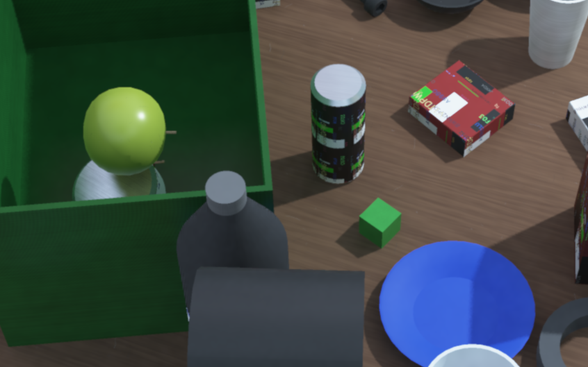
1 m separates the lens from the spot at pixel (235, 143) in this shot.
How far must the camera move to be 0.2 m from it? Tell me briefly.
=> Going by the figure you gave, it's 0.8 m.
